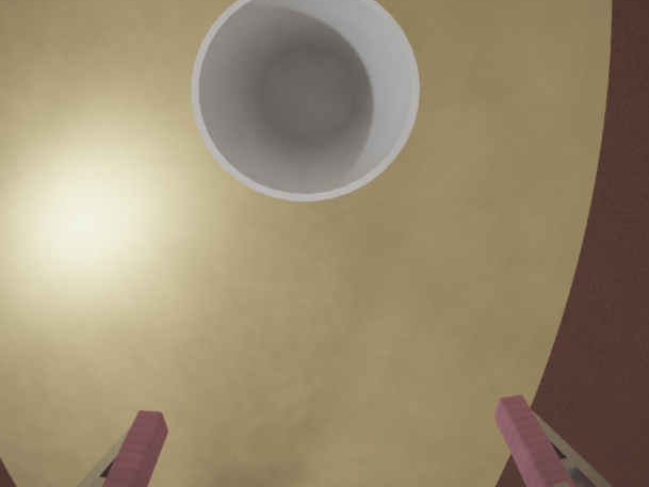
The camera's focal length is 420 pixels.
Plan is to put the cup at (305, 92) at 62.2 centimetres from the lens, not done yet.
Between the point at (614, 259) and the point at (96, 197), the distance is 142.1 centimetres.
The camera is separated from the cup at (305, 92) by 25.1 centimetres.
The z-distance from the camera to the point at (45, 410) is 34.4 centimetres.
